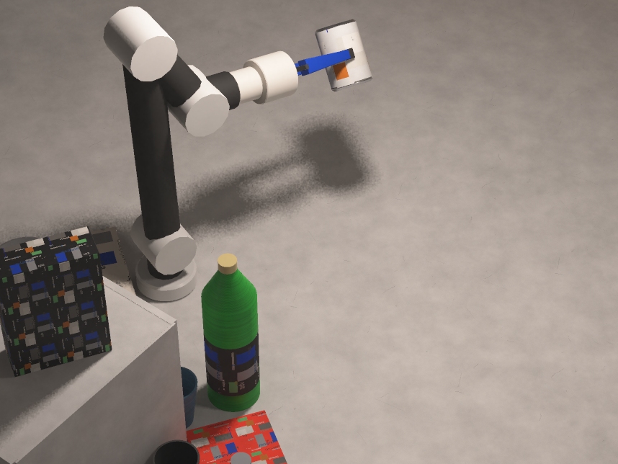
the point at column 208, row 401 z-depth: 2.7 meters.
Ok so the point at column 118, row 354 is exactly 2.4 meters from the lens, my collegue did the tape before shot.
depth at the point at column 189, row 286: 2.93 meters.
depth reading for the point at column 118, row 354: 2.4 meters.
